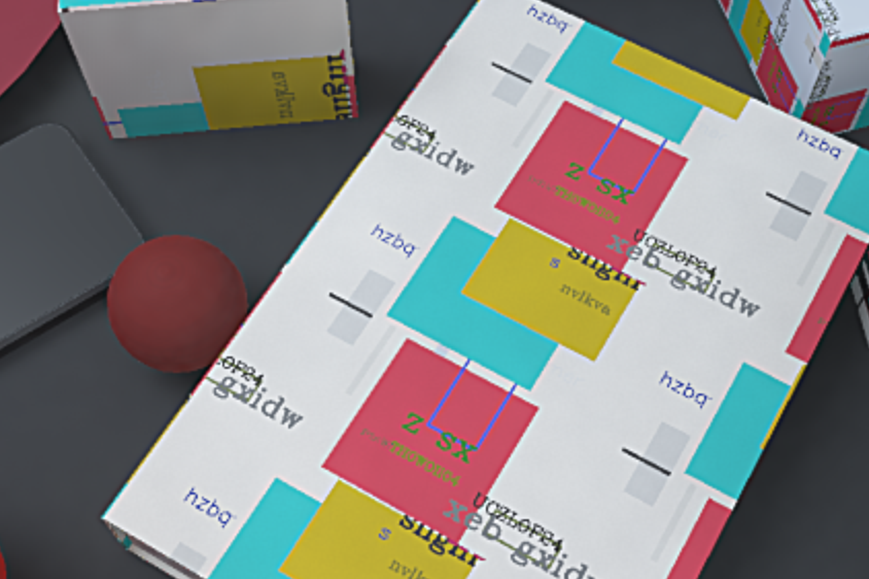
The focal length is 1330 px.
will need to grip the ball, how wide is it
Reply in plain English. Roughly 3.9 cm.
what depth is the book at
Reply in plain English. It's 39.7 cm away.
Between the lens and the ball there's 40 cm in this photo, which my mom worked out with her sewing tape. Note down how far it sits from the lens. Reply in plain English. 40 cm from the camera.
